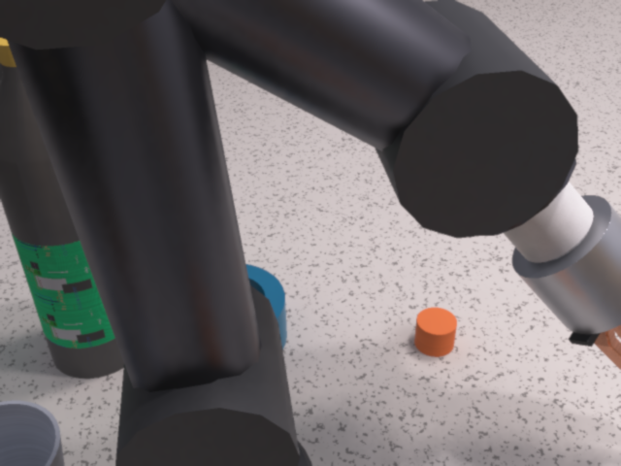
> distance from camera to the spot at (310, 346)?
27.3 in.
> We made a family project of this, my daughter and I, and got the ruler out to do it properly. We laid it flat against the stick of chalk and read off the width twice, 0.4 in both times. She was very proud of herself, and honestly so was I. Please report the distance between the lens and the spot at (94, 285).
24 in.
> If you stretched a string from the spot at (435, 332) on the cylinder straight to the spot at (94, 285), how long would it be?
12.2 in.
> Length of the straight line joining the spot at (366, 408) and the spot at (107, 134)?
15.9 in.
